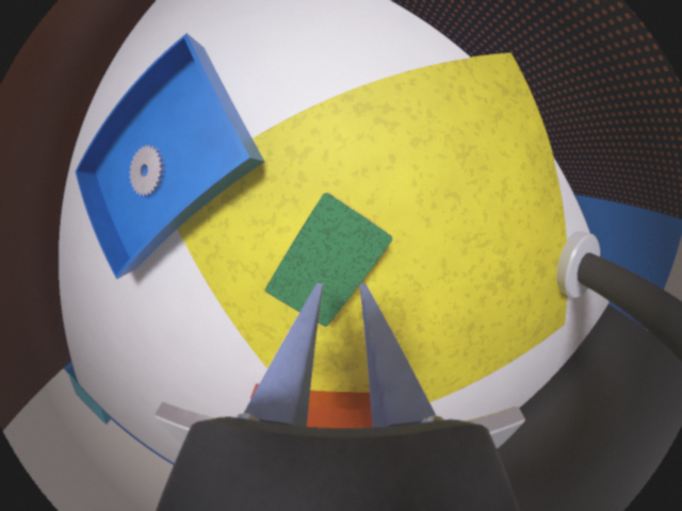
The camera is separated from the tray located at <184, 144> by 7 inches.
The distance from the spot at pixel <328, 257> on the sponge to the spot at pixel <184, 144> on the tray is 7 inches.
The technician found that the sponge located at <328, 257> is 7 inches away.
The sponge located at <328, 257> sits 7 inches from the camera.
